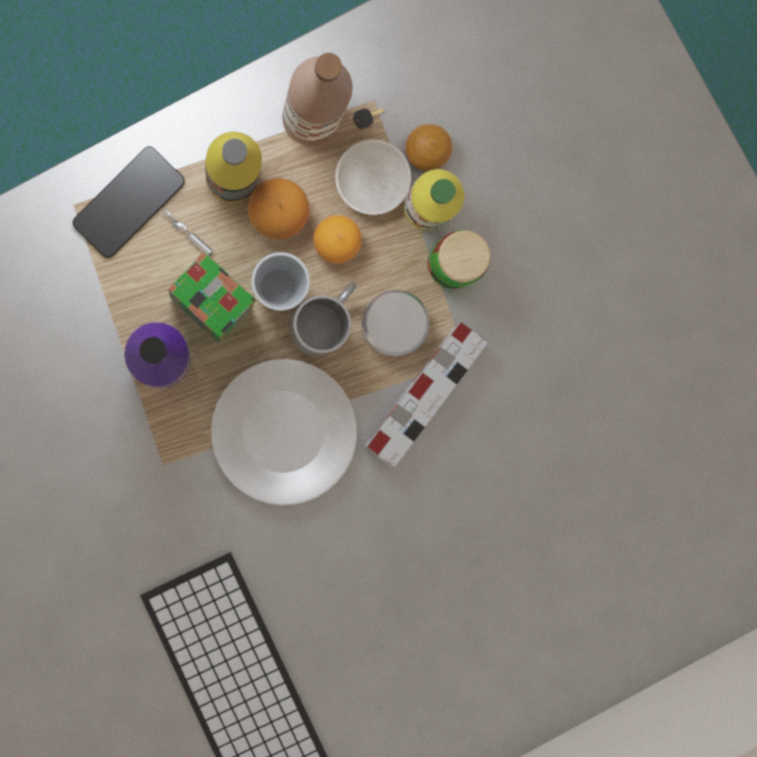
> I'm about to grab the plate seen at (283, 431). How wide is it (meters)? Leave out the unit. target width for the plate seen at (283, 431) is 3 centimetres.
0.19
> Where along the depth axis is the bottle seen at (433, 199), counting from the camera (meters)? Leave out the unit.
1.88
